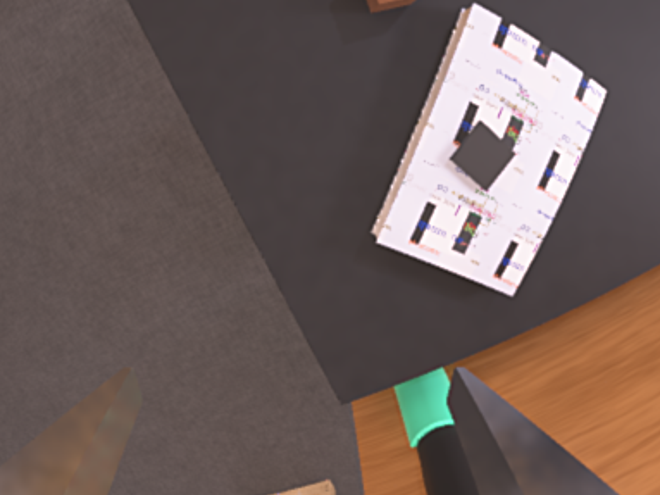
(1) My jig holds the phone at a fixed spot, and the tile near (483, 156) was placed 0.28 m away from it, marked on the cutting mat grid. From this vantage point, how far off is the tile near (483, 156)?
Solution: 0.28 m.
